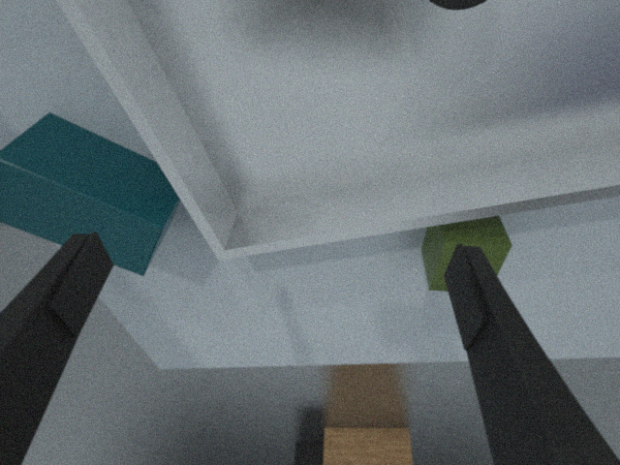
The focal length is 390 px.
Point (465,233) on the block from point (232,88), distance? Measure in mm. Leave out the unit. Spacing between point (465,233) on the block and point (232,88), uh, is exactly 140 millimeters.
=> 140
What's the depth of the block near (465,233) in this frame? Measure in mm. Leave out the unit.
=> 206
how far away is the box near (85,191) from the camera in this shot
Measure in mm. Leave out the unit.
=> 185
